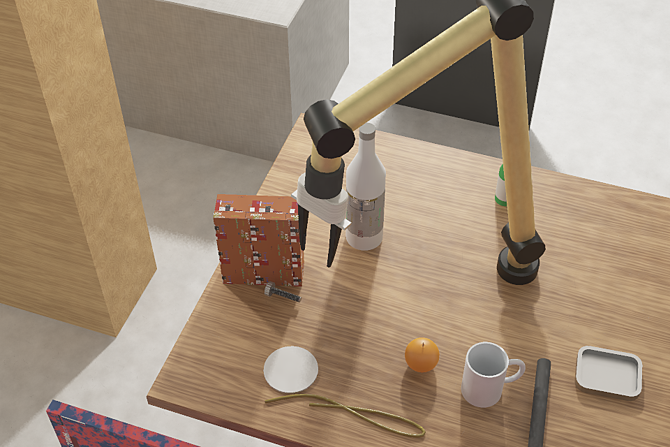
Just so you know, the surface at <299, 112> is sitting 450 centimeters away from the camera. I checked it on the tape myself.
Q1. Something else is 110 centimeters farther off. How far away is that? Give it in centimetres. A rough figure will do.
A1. 560 centimeters

